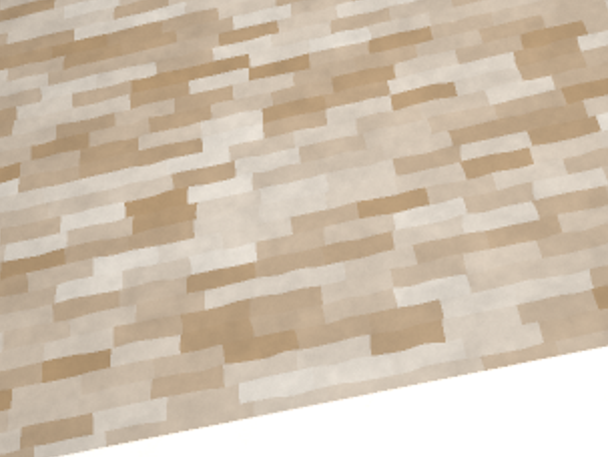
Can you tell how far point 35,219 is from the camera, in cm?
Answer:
139
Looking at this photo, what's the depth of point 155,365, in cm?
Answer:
121
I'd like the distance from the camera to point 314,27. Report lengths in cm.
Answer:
147
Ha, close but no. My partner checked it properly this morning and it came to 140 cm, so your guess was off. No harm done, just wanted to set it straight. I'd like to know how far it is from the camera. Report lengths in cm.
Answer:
140
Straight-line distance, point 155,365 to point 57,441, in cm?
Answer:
16
